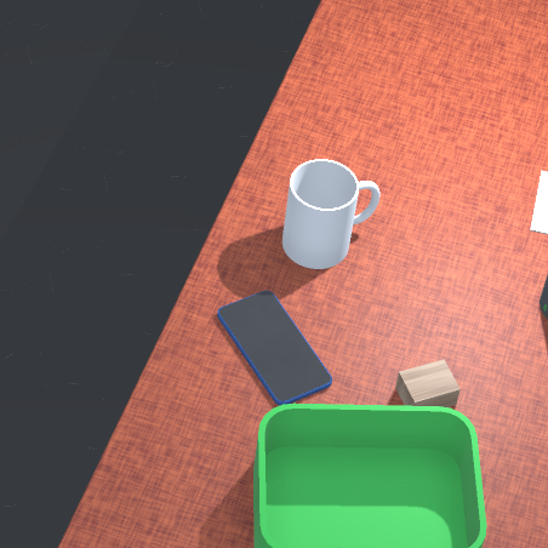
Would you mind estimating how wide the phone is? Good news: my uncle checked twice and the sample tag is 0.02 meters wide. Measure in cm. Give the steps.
Depth ~ 210.4 cm
Opposite edges: (249, 364), (299, 330)
Size in the image = sqrt((299 - 249)**2 + (364 - 330)**2) = 60 px
Focal length ~ 1840 px
Actual size = depth * size in the image / focal length = 210.4 * 60 / 1840 = 6.9 cm
